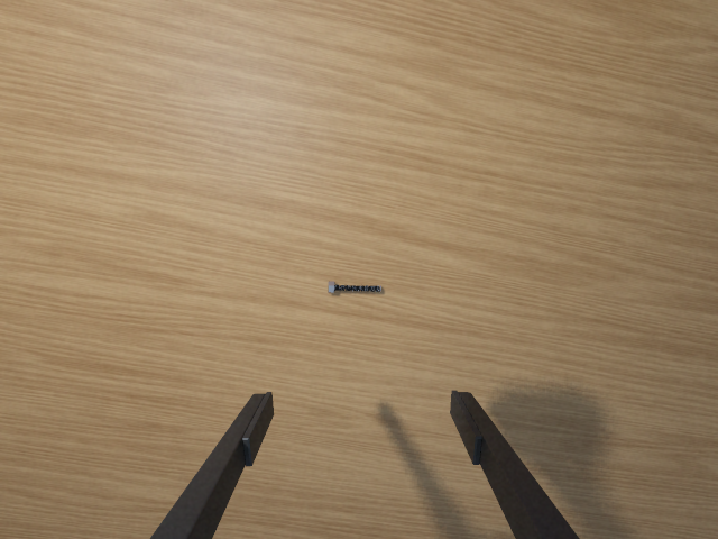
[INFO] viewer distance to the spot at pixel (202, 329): 23.1 cm
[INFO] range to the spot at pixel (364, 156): 20.8 cm
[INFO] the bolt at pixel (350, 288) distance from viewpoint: 22 cm
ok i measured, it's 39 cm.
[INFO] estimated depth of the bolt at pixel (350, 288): 39 cm
